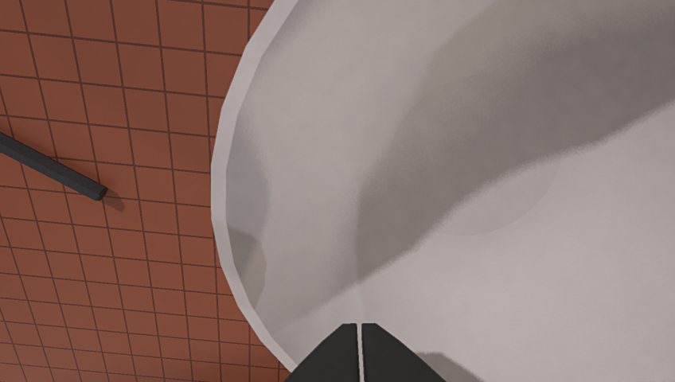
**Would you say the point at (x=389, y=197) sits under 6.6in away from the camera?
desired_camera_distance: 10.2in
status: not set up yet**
yes

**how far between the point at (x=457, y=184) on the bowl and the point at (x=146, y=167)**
roughly 4in

